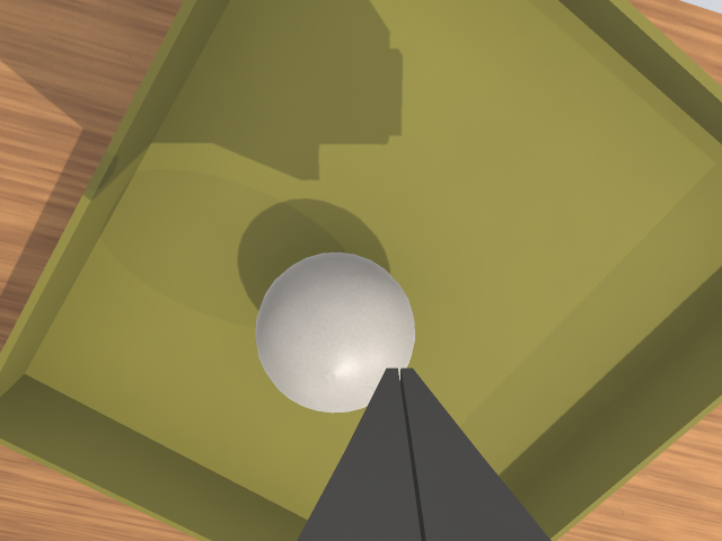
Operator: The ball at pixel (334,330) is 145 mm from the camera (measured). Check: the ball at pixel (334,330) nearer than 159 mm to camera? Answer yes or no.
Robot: yes
